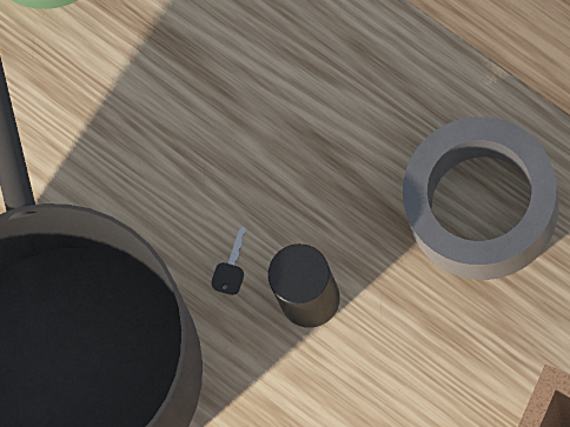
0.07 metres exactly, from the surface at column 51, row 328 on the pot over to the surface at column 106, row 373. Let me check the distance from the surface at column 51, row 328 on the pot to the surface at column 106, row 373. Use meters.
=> 0.07 metres
